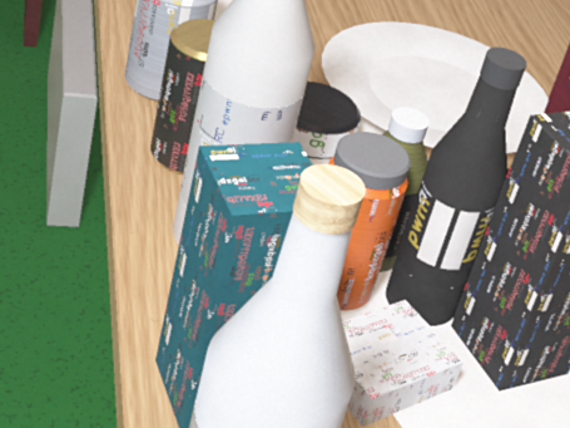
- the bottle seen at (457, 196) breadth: 5.7cm
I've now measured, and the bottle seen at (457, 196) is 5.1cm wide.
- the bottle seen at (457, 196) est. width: 5.1cm
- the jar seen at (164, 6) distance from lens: 92.5cm
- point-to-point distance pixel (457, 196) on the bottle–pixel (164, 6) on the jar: 30.2cm
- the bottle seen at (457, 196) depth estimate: 77.2cm
